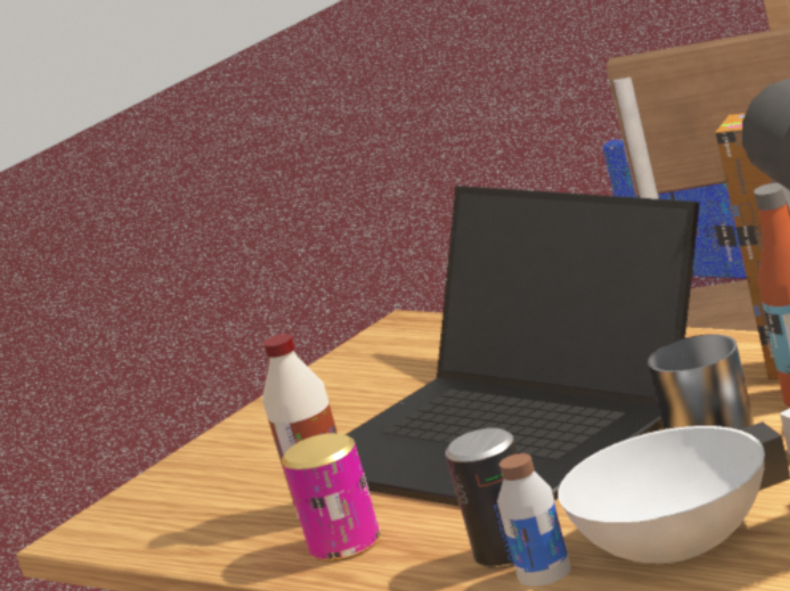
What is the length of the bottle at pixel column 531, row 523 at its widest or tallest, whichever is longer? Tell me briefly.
0.13m, roughly.
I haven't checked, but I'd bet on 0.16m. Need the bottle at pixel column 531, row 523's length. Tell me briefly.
Around 0.13m long.
